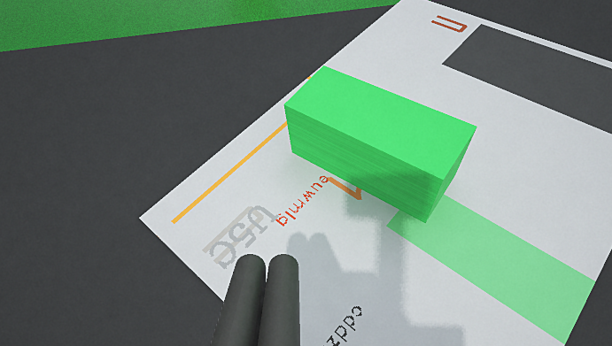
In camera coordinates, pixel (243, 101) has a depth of 12.2 in.
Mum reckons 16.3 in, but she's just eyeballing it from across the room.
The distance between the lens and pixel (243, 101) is 12.2 in.
